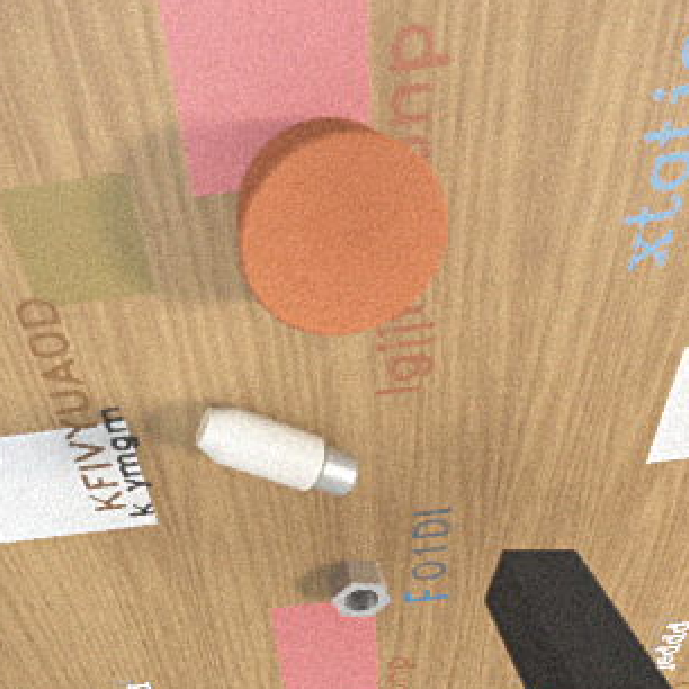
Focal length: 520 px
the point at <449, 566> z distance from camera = 20.9 cm.
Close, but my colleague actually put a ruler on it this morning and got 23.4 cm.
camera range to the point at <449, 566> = 23.4 cm.
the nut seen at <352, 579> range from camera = 21.2 cm.
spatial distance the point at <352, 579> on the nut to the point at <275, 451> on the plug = 8.3 cm.
